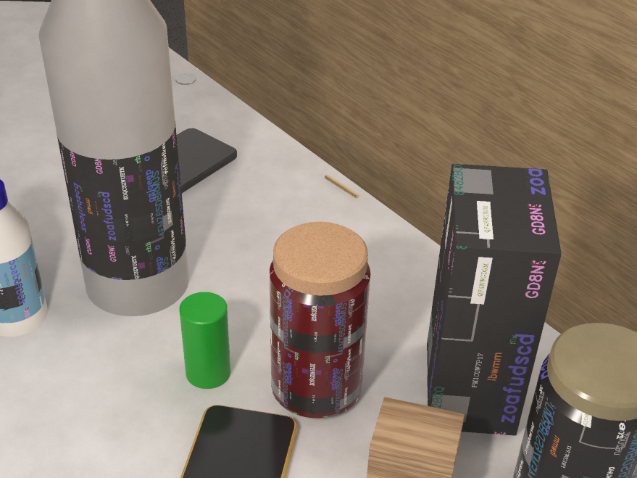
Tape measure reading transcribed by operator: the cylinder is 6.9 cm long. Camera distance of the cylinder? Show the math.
Actual size ≈ 6.9 cm (as stated)
Opposite edges: (202, 291), (207, 388)
Size in the image = sqrt((207 - 202)^2 + (388 - 291)^2) = 97 px
Focal length ≈ 990 px
Distance = focal length * actual size / size in the image = 990 * 6.9 / 97 = 70.4 cm
